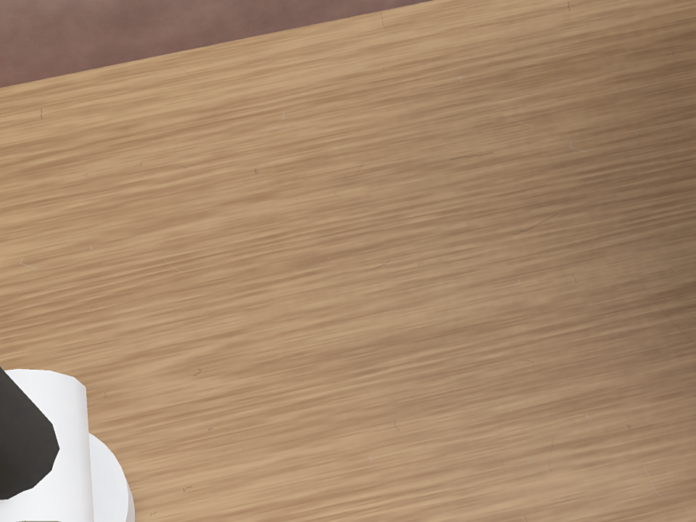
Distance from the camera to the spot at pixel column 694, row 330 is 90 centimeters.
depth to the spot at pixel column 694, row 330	90 centimeters
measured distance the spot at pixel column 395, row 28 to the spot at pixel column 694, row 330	24.5 centimeters
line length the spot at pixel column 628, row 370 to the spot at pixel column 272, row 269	19.6 centimeters
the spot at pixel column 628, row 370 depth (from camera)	89.1 centimeters
